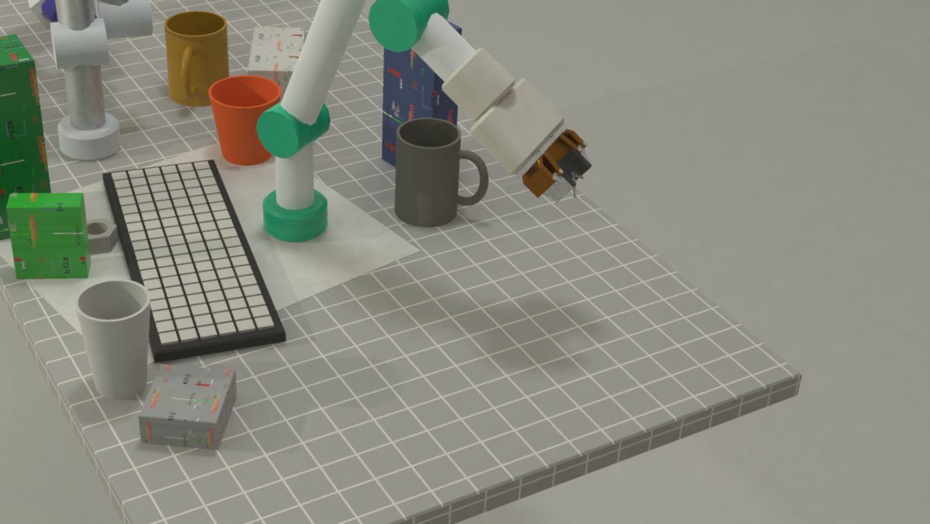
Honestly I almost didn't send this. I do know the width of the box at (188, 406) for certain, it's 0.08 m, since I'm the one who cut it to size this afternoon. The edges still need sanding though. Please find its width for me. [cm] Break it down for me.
Actual span = 8.0 cm (given)
Answer: 8.0 cm
